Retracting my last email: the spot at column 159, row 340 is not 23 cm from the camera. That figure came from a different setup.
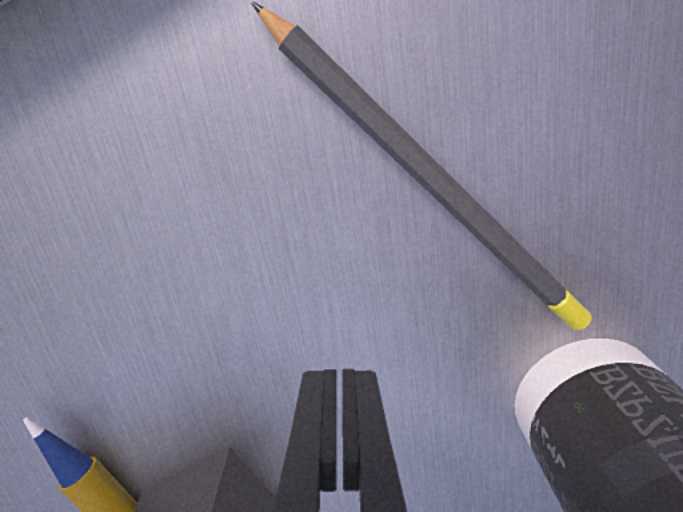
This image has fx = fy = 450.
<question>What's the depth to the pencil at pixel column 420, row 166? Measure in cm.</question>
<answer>13 cm</answer>
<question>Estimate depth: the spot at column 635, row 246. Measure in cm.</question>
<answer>15 cm</answer>
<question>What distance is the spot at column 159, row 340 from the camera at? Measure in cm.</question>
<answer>16 cm</answer>
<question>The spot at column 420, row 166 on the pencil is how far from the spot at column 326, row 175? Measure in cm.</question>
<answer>3 cm</answer>
